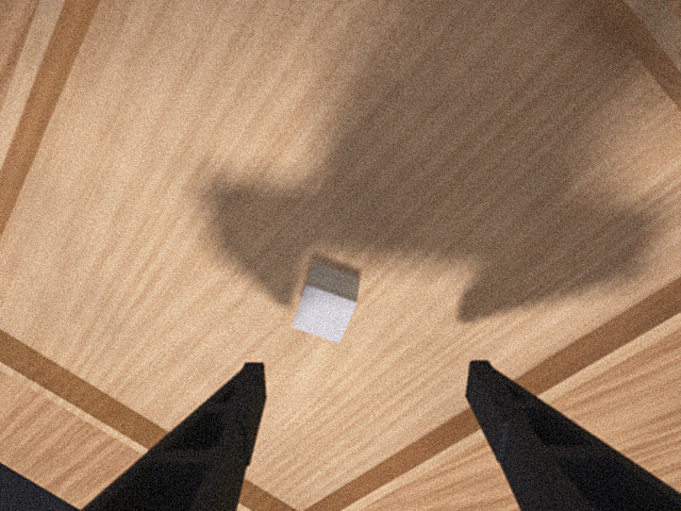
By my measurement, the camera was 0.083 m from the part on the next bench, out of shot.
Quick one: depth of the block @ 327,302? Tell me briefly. Approximately 0.129 m.
